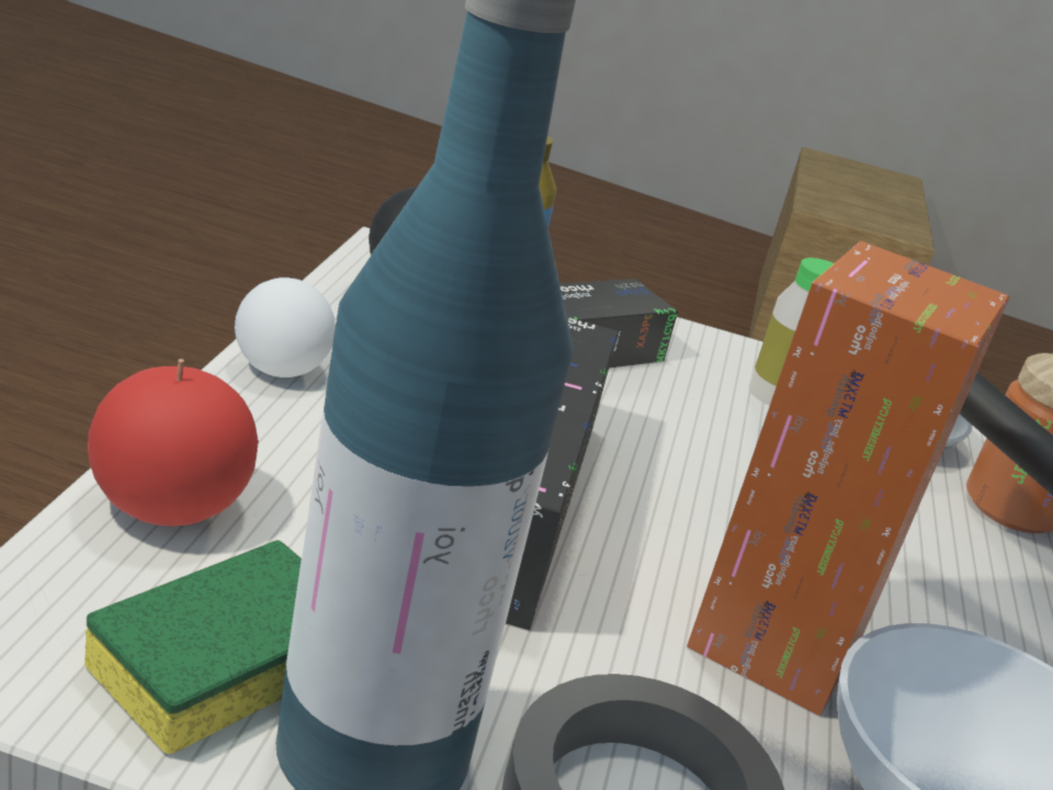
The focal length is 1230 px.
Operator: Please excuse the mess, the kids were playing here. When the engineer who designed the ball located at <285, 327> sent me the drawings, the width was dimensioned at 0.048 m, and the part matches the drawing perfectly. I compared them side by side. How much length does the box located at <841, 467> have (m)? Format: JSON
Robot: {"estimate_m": 0.176}
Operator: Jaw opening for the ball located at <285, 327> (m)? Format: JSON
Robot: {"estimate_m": 0.048}
